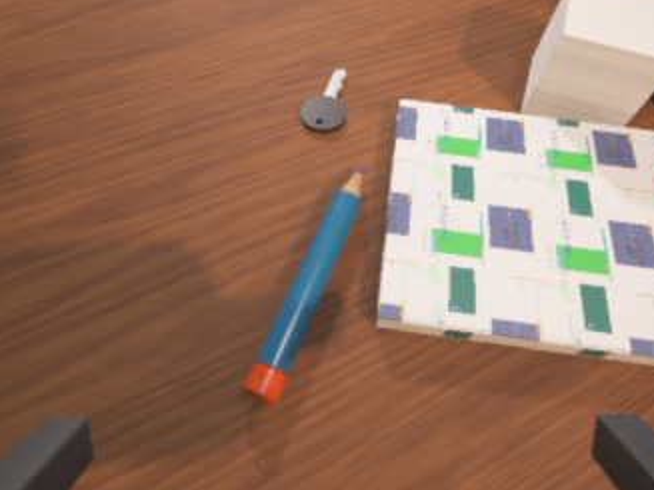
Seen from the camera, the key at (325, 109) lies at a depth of 0.239 metres.
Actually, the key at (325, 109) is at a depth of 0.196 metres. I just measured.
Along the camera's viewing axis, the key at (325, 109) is 0.196 metres out.
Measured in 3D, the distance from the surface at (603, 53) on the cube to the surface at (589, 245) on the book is 0.075 metres.
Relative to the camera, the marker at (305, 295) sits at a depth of 0.147 metres.
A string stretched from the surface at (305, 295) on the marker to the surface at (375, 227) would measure 0.043 metres.
